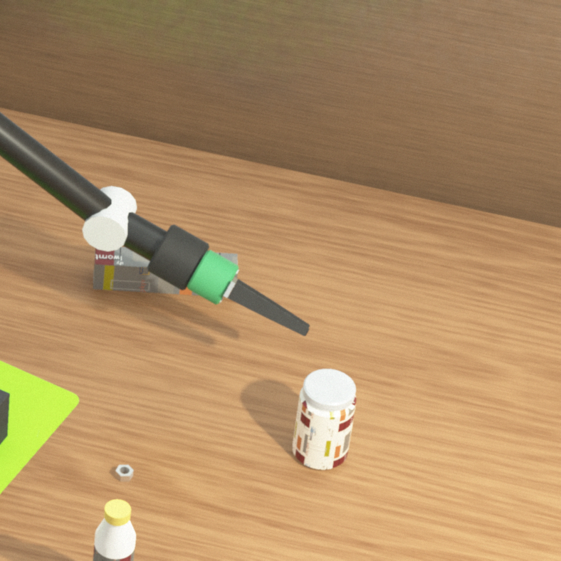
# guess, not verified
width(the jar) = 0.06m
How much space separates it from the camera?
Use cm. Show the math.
Physical span: about 6.7 cm
Opposite edges: (297, 415), (351, 423)
Span in pixels = sqrt((351 - 297)^2 + (423 - 415)^2) = 55 px
Focal length: about 3030 px
Distance = focal length * physical span / span in pixels = 3030 * 6.7 / 55 = 369.1 cm
